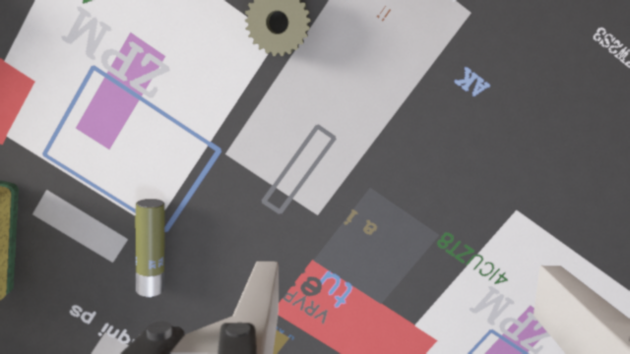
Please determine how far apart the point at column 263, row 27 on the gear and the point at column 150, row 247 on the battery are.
~12.3 cm
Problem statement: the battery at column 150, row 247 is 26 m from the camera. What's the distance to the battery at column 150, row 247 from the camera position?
26 m can't be right. It looks like about 26 cm.
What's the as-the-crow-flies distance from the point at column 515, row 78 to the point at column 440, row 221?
~8 cm
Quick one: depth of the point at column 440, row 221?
~26.9 cm
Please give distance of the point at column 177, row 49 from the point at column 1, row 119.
~9.7 cm
